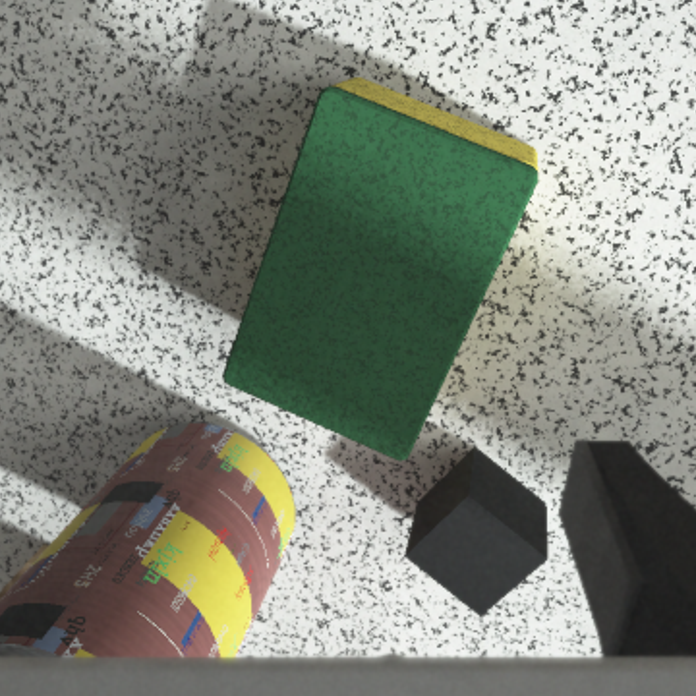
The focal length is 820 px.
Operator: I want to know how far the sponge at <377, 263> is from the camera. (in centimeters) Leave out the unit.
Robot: 21.8
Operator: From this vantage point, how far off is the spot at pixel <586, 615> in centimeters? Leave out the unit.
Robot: 29.3
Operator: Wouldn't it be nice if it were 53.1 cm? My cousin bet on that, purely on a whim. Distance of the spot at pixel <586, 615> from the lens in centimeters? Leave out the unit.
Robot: 29.3
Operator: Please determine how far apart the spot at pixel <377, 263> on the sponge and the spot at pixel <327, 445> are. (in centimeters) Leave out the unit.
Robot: 9.2
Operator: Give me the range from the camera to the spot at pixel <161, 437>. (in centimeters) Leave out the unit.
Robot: 28.6
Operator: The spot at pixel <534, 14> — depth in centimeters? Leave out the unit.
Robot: 22.5
